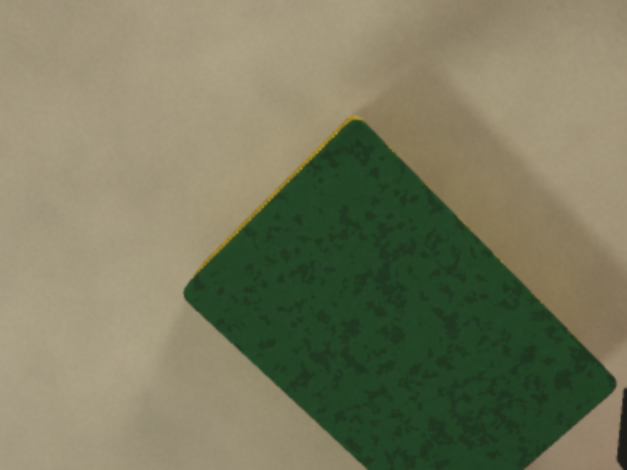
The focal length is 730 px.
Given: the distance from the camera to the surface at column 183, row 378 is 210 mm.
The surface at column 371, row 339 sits 178 mm from the camera.
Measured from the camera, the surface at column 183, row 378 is 210 mm away.
